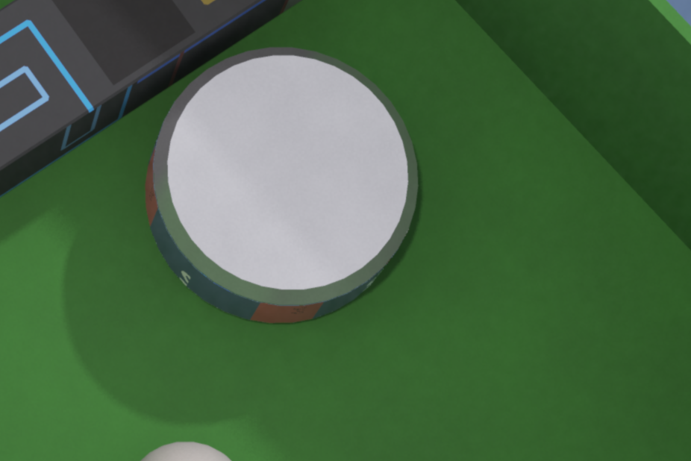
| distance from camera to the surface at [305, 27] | 101.5 centimeters |
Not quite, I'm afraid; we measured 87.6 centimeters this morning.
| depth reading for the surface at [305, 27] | 87.6 centimeters |
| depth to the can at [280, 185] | 83.2 centimeters |
